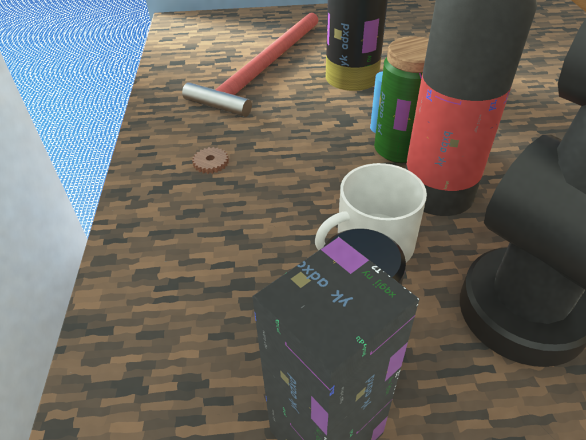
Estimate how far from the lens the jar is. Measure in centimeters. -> Somewhere near 58.2 cm.
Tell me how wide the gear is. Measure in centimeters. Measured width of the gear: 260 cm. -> Roughly 4.6 cm. The 260 cm figure must have the wrong number or unit.
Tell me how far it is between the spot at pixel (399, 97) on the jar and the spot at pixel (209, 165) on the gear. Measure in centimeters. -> Around 25.6 cm, point to point.
